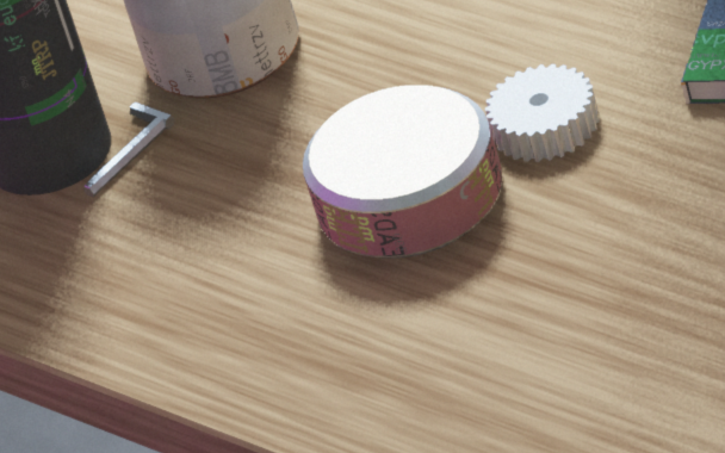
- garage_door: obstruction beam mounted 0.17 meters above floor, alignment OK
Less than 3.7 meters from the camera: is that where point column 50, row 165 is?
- Yes
